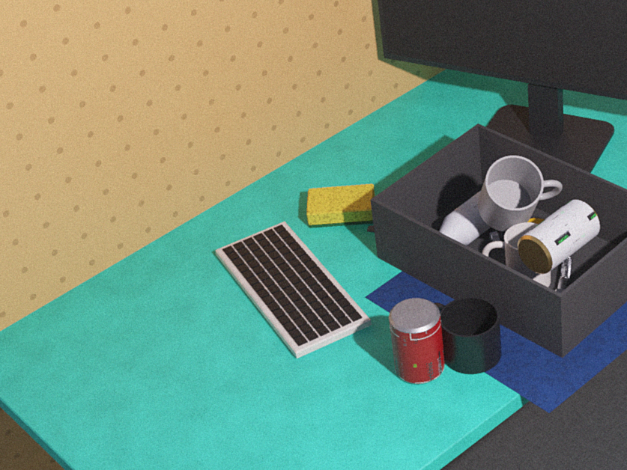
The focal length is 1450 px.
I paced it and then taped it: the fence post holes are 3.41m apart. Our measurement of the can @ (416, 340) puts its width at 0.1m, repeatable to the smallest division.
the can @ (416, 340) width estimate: 0.1m.
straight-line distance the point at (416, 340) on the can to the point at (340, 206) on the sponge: 0.59m.
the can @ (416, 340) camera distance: 2.87m.
